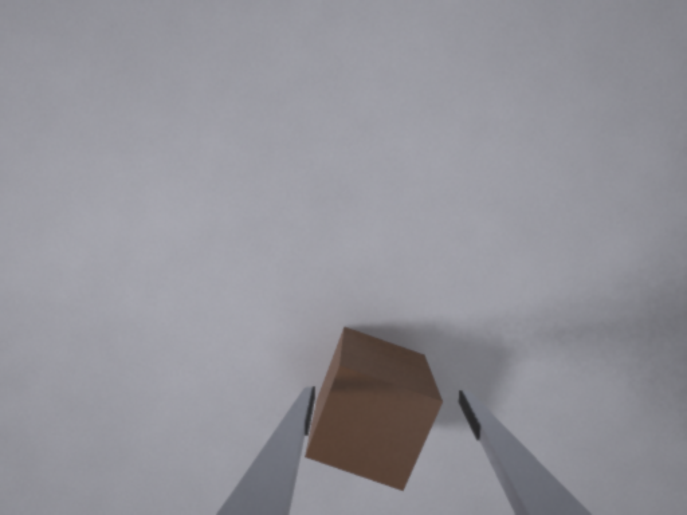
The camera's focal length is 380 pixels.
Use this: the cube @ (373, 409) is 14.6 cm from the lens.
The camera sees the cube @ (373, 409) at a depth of 14.6 cm.
